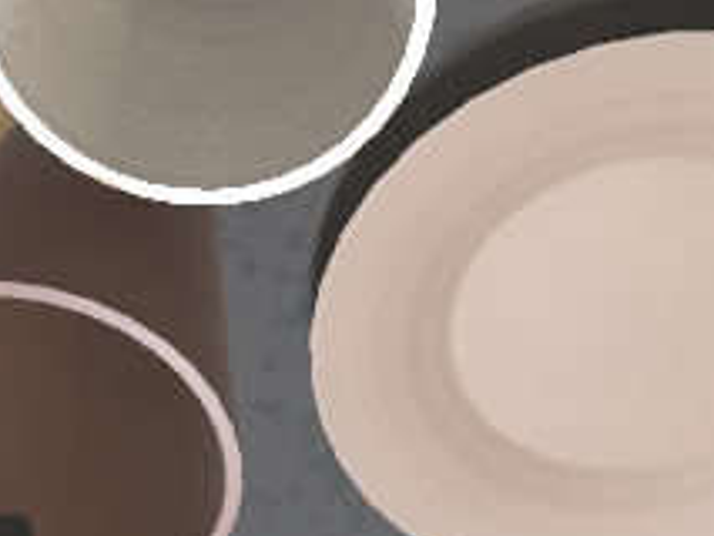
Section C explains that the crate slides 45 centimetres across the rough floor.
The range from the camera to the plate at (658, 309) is 34 centimetres.
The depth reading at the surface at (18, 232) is 22 centimetres.
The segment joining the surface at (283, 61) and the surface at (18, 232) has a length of 7 centimetres.
